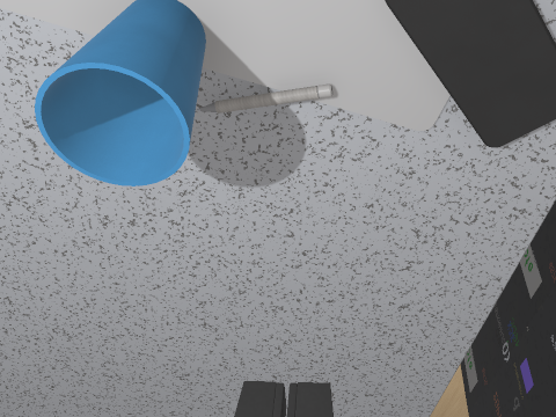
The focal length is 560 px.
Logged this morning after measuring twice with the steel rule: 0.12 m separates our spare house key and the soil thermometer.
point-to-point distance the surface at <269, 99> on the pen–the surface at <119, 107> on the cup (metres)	0.098
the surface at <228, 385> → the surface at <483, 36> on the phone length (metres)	0.504
